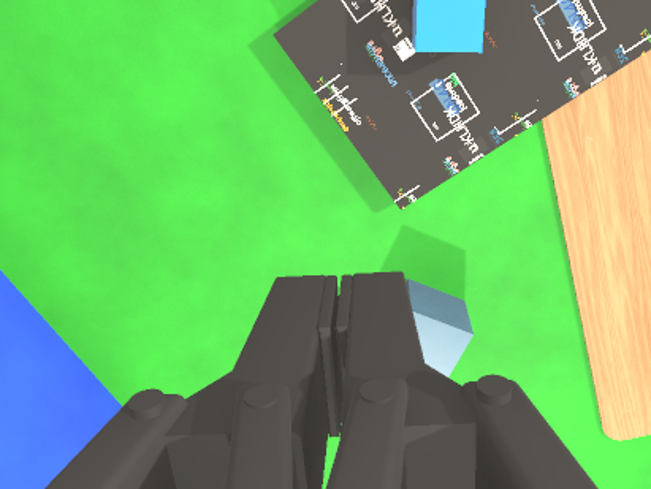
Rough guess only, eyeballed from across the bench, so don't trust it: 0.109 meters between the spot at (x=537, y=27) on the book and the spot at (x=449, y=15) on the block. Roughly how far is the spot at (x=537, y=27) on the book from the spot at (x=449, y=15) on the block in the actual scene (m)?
0.059
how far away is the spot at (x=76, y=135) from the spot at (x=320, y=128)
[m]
0.138
